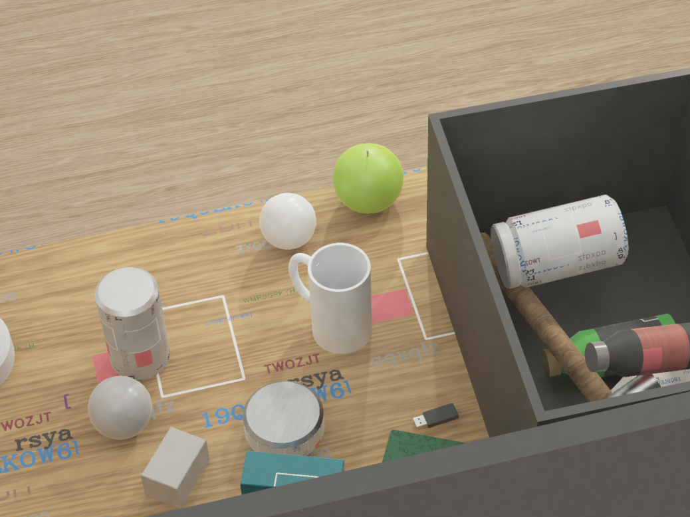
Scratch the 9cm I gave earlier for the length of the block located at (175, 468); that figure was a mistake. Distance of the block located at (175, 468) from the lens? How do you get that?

True size ≈ 7.4 cm
Opposite edges: (156, 499), (193, 436)
Size in the image = √((193 − 156)² + (499 − 436)²) = 73 px
Focal length ≈ 1640 px
Distance from the camera = focal length × true size ÷ size in the image = 1640 × 7.4 ÷ 73 = 166.2 cm
